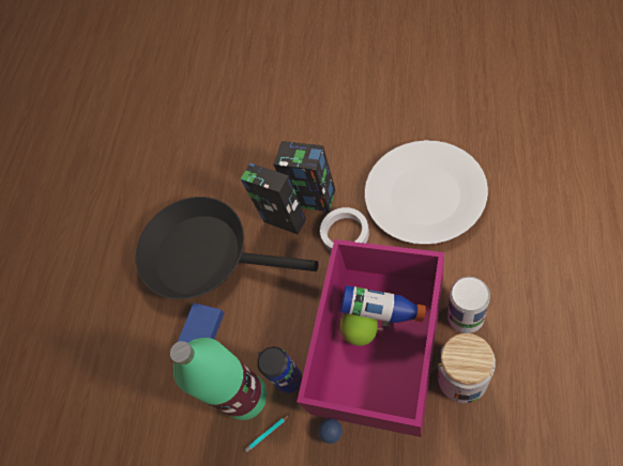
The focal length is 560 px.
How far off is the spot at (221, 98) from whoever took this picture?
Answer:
1414 mm
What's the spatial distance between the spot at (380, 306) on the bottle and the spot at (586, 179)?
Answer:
519 mm
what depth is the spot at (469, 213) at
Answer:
1126 mm
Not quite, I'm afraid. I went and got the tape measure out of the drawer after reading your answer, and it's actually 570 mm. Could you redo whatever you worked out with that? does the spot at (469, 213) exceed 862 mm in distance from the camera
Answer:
no
